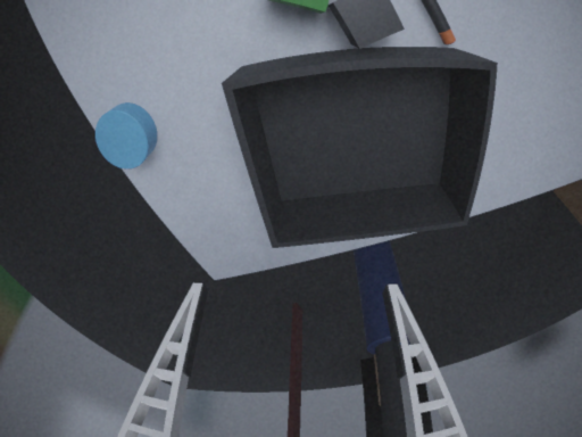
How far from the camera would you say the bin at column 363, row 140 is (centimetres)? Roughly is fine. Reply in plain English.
About 21 centimeters from the camera.
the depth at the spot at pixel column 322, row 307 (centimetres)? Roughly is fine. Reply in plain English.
Close to 205 centimeters.
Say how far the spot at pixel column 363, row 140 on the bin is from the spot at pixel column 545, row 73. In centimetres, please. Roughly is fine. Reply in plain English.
19 centimeters or so.
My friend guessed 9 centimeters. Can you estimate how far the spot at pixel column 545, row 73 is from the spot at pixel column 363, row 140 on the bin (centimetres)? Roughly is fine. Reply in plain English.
Roughly 19 centimeters in a straight line.
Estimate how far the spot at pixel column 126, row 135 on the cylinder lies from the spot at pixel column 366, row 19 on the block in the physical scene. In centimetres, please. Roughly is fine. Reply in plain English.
Estimated: 19 centimeters.
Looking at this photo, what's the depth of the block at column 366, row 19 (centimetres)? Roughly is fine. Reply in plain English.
About 12 centimeters.
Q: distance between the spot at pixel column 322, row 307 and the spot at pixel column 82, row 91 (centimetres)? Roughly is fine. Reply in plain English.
Straight line: 208 centimeters.
